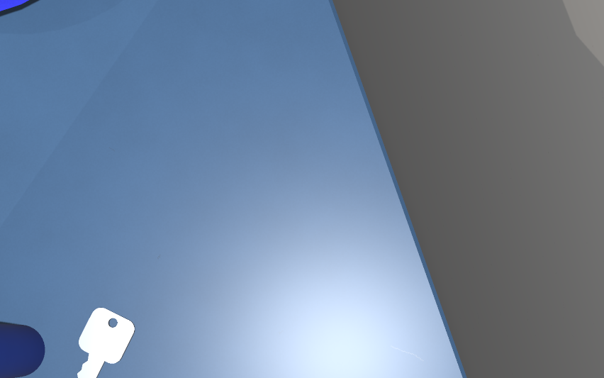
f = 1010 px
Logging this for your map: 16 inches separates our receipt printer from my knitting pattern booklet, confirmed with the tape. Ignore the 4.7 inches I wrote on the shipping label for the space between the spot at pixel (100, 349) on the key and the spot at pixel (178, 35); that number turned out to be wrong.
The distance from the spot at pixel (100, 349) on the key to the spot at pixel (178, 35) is 5.6 inches.
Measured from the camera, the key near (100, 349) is 16.7 inches away.
